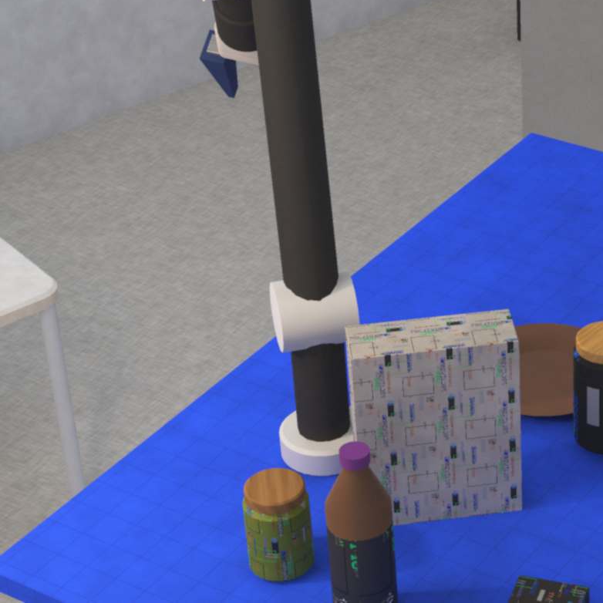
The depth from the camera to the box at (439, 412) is 2.1 metres.
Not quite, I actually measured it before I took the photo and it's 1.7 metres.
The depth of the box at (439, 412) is 1.7 metres.
